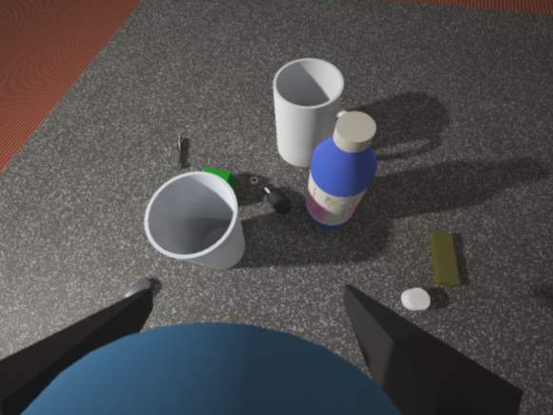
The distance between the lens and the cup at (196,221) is 11.5 in.
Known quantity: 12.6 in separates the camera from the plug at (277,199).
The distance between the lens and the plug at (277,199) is 12.6 in.
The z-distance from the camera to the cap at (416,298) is 10.6 in.
